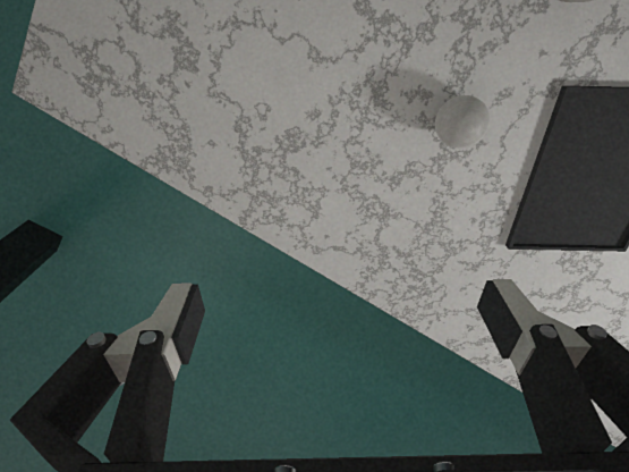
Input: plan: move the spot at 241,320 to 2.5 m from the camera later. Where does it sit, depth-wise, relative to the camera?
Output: 1.848 m
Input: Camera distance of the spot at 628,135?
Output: 0.405 m
